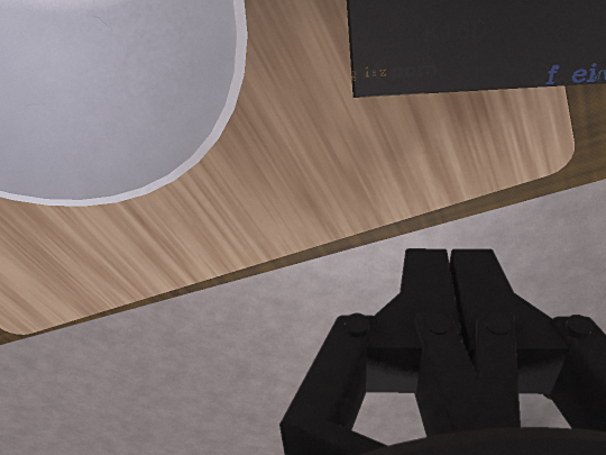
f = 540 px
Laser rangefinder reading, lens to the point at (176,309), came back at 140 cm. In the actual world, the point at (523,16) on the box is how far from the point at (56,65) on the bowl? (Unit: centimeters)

The point at (523,16) on the box and the point at (56,65) on the bowl are 14.1 cm apart.

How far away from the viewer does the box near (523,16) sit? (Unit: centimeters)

The camera sees the box near (523,16) at a depth of 11.5 cm.

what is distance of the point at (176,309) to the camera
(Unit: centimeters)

Along the camera's viewing axis, the point at (176,309) is 140 cm out.

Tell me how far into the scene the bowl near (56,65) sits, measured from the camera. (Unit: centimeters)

Relative to the camera, the bowl near (56,65) sits at a depth of 17.7 cm.

